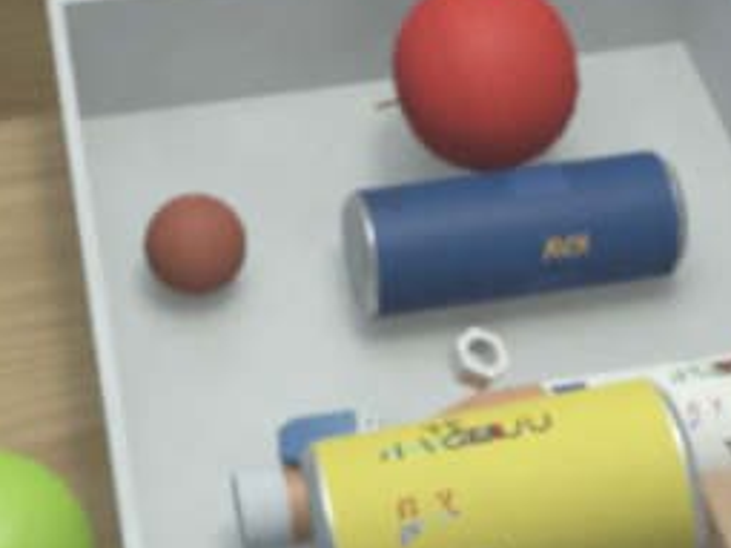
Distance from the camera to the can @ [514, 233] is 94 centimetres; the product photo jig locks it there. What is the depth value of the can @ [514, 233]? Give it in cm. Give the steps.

Depth ≈ 94.0 cm, as given
So the depth is 94.0 cm.
